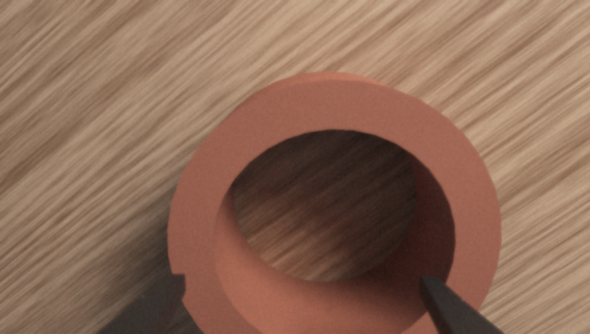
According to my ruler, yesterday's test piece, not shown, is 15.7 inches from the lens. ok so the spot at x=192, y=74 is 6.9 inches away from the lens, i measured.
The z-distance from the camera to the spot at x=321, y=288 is 7.6 inches.
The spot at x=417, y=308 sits 6 inches from the camera.
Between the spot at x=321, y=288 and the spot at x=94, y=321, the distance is 4 inches.
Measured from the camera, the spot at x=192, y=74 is 6.9 inches away.
